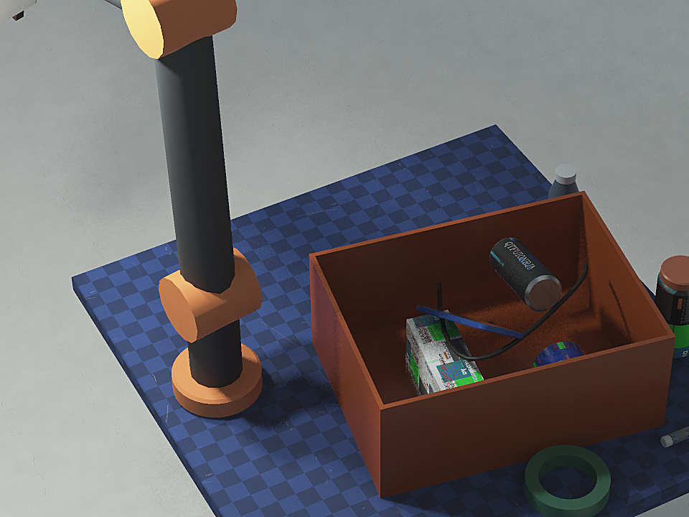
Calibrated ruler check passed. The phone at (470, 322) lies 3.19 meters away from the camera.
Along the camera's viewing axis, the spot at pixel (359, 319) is 3.47 meters out.
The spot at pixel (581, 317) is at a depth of 3.51 meters.
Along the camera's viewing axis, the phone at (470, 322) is 3.19 meters out.
